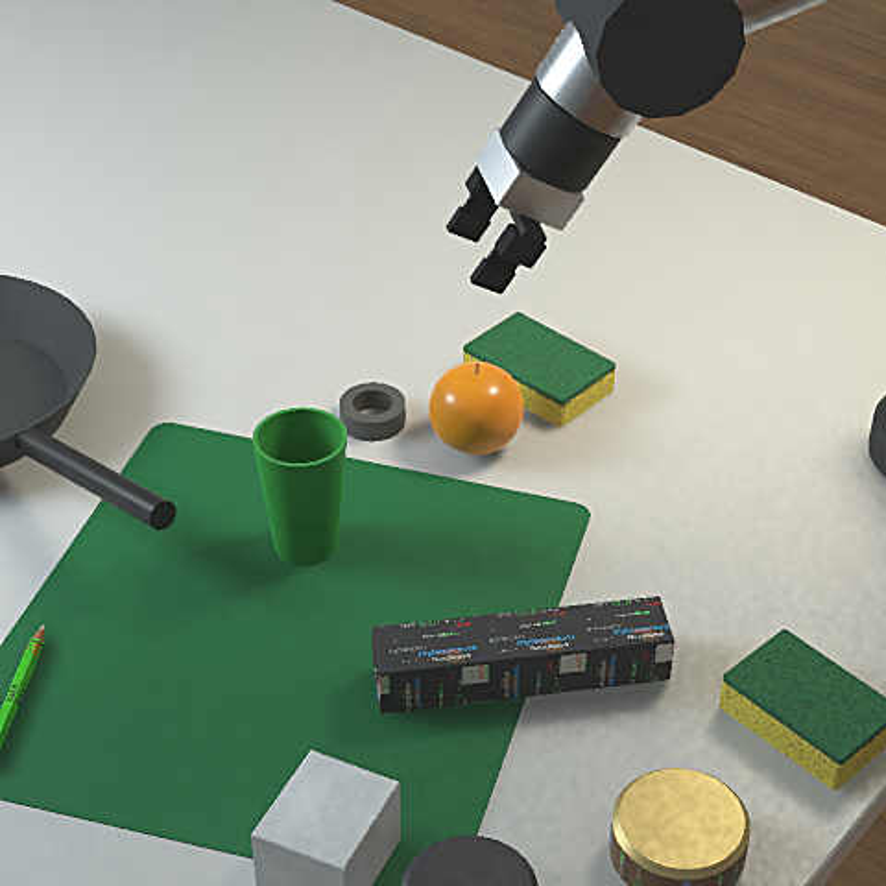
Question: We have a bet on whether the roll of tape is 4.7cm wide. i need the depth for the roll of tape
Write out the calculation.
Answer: Real span ≈ 5.0 cm
Edges: (340, 411), (405, 411)
Apparent span = 405 − 340 = 65 px
Focal length ≈ 1780 px
Distance = focal length × real span / apparent span = 1780 × 5.0 / 65 = 136.9 cm
